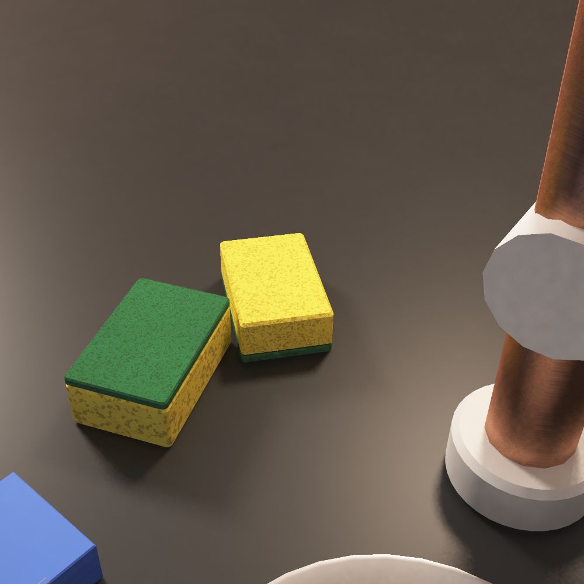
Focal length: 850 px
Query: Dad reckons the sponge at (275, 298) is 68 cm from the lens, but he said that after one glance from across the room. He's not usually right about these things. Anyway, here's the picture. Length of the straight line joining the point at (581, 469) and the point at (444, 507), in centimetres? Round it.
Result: roughly 8 cm
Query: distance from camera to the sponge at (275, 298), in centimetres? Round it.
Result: roughly 57 cm
